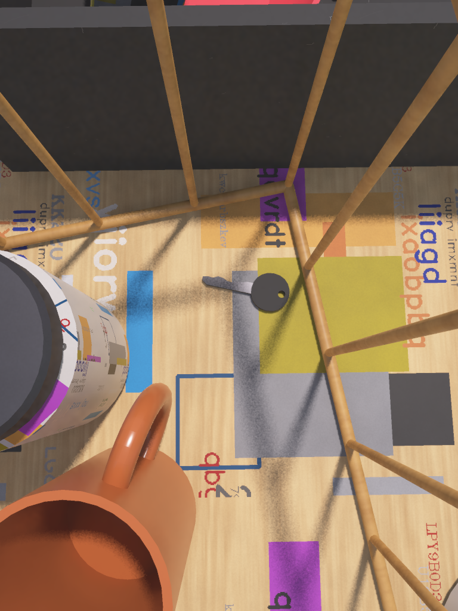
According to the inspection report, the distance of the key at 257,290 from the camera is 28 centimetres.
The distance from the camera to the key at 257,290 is 28 centimetres.
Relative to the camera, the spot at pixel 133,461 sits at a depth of 17.7 centimetres.
